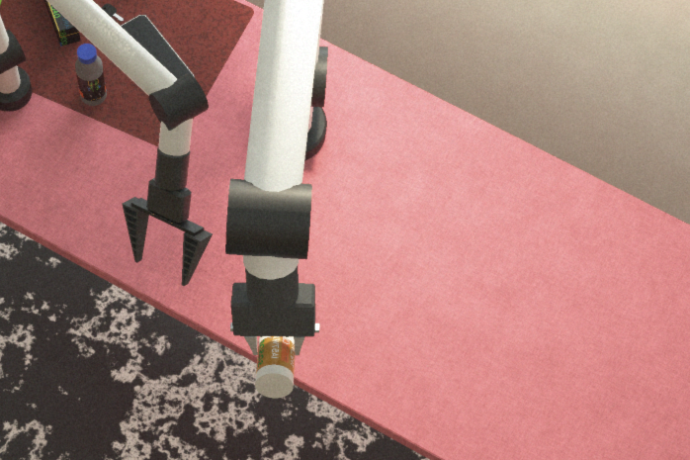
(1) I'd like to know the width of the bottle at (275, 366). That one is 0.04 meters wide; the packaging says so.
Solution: 0.04 meters
